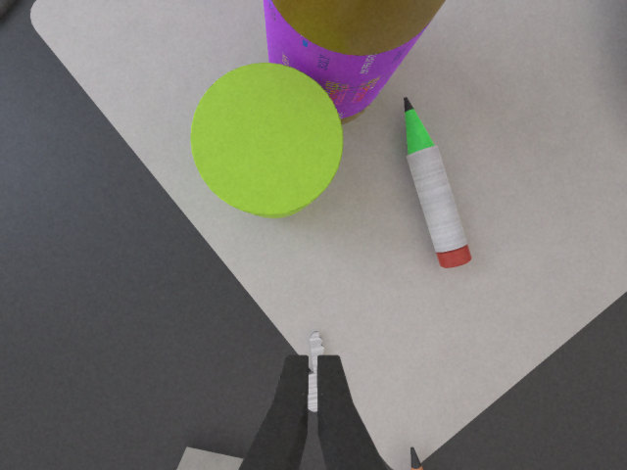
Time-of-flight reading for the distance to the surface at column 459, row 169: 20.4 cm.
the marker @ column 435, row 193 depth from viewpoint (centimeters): 18.7
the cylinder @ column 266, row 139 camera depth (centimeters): 13.1
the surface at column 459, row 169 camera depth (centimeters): 20.4
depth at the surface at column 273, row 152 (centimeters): 13.1
